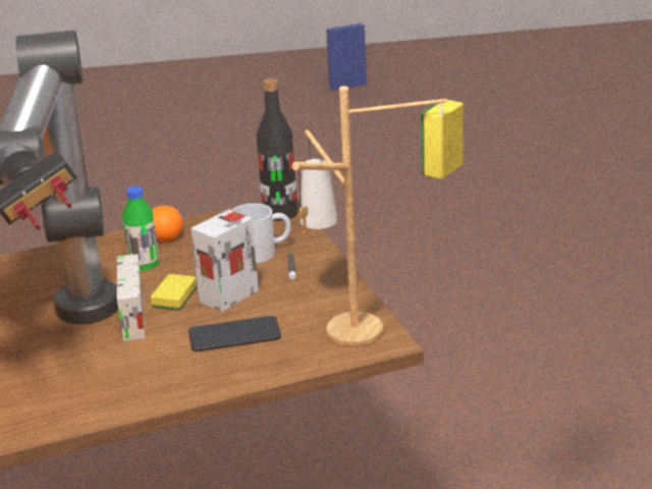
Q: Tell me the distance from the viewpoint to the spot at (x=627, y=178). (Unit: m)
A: 4.21
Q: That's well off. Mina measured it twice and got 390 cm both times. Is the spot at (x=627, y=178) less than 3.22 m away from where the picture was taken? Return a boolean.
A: false
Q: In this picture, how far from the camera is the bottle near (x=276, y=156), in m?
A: 2.32
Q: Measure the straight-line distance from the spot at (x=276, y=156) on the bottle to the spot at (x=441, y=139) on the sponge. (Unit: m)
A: 0.56
